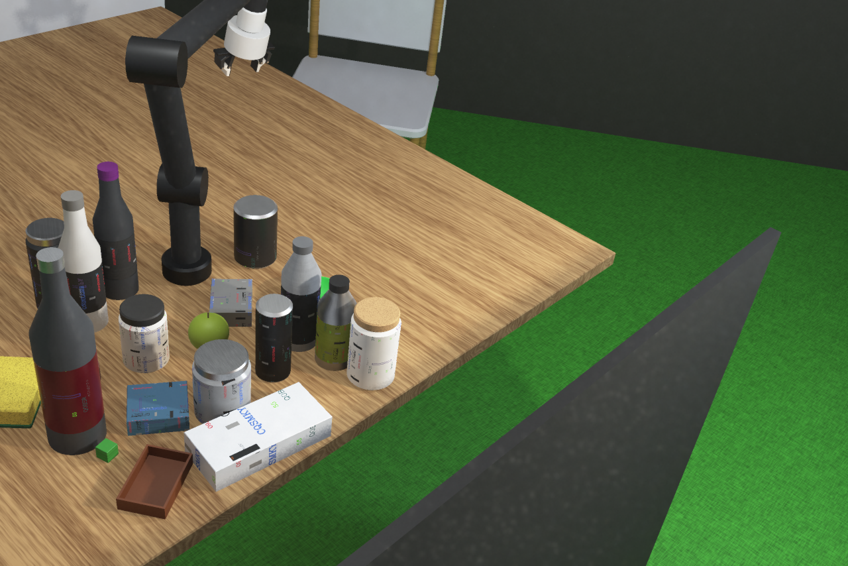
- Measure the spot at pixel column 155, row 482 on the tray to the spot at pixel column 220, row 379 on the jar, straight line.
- 0.156 m
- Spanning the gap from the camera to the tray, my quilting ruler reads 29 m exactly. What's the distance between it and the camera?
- About 1.221 m, going by the photo. Is 29 m a typo?
